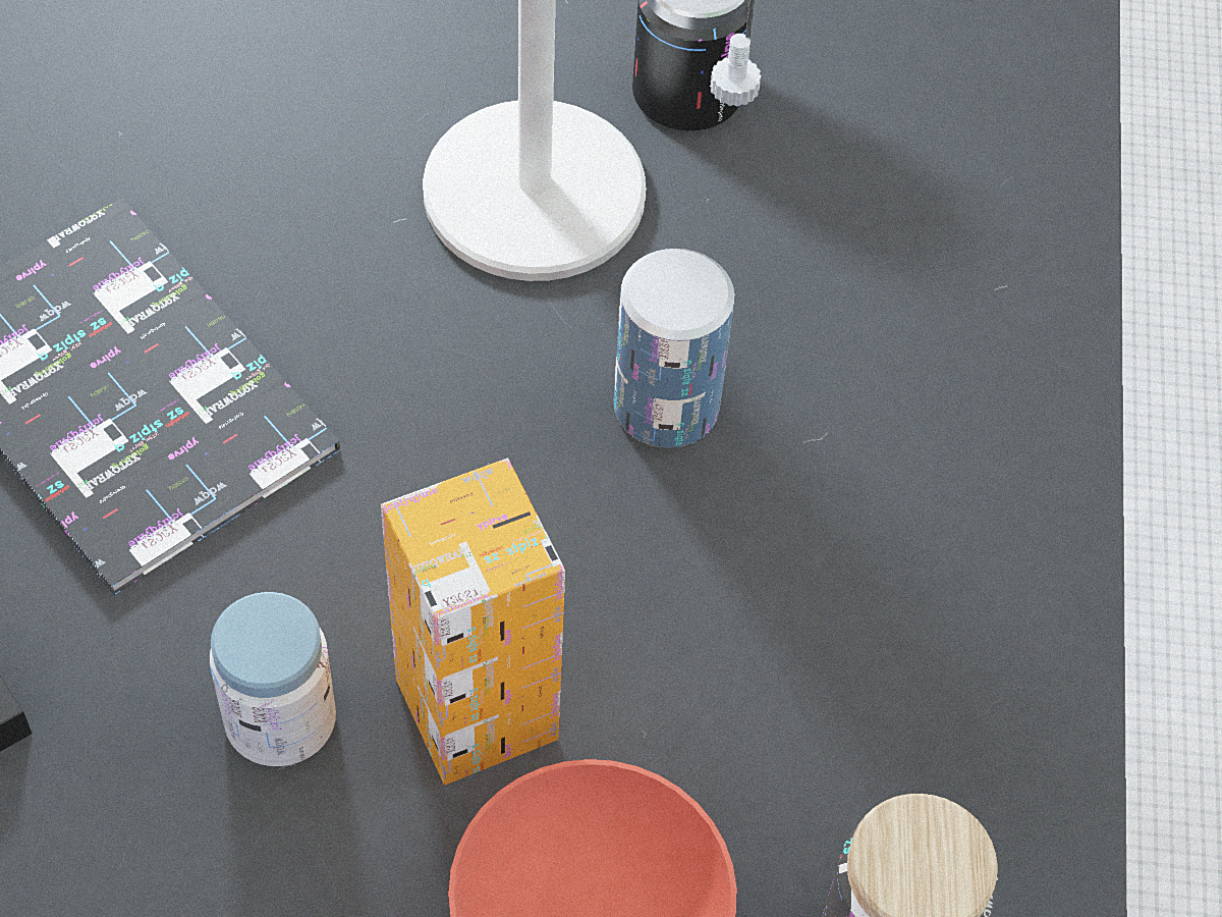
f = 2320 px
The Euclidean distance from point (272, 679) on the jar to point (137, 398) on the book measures 0.27 metres.
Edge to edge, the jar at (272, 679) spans 0.06 metres.
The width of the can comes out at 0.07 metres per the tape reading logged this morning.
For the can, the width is 0.07 metres.
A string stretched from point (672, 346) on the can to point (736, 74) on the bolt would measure 0.18 metres.
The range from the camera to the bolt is 1.46 metres.
